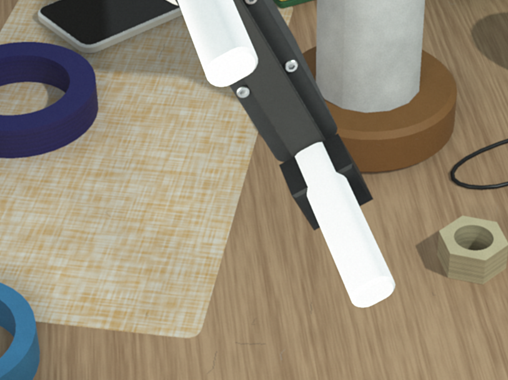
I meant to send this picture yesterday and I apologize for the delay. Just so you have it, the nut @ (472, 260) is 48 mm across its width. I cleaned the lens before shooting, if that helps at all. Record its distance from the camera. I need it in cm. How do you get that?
True size ≈ 4.8 cm (as stated)
Endpoints: (438, 243), (507, 256)
Size in the image = √((507 − 438)² + (256 − 243)²) = 70 px
Focal length ≈ 1460 px
Distance from the camera = focal length × true size / size in the image = 1460 × 4.8 / 70 = 100.1 cm
